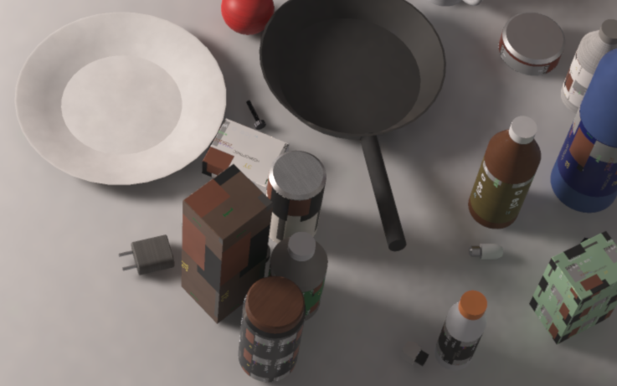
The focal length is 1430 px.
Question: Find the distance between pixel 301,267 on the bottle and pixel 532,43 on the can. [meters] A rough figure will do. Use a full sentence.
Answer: Between pixel 301,267 on the bottle and pixel 532,43 on the can, the distance is 0.5 m.

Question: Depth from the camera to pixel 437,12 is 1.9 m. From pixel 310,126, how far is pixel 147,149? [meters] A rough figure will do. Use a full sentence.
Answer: The direct distance between pixel 310,126 and pixel 147,149 works out to 0.2 m.

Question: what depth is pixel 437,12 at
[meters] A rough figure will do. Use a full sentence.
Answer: The scene depth at pixel 437,12 is 1.9 m.

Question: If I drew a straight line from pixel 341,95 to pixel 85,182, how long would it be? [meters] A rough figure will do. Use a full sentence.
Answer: The Euclidean distance from pixel 341,95 to pixel 85,182 measures 0.3 m.

